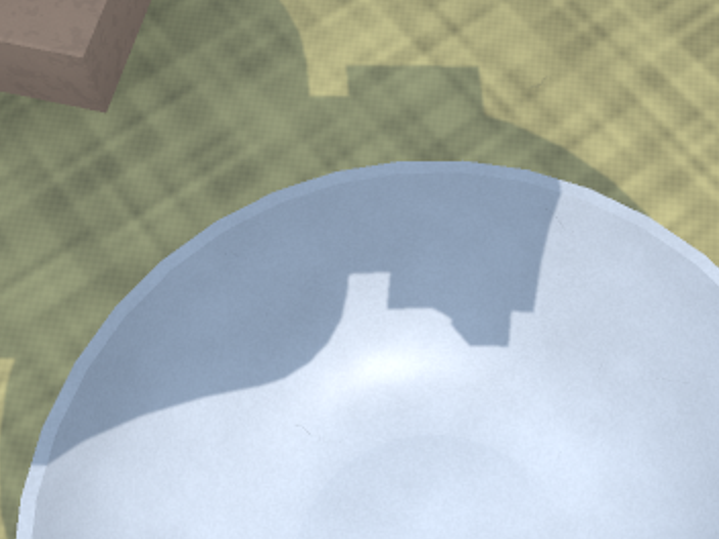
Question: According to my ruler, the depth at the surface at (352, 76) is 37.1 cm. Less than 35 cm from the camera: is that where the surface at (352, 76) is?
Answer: No

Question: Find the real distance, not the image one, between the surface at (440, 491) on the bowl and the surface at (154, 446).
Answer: 7.6 cm

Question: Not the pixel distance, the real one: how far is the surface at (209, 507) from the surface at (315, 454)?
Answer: 3.2 cm

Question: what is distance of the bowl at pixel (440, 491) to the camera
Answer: 31.1 cm

